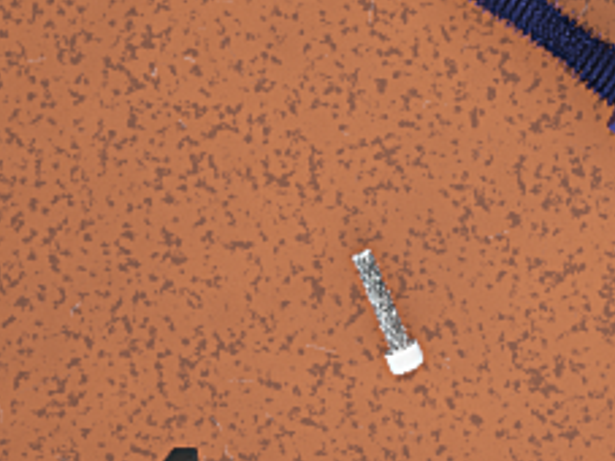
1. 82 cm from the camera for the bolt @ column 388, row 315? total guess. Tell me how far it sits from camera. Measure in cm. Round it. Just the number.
28
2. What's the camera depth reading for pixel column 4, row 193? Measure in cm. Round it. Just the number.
32
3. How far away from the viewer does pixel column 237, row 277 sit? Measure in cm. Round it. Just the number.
30
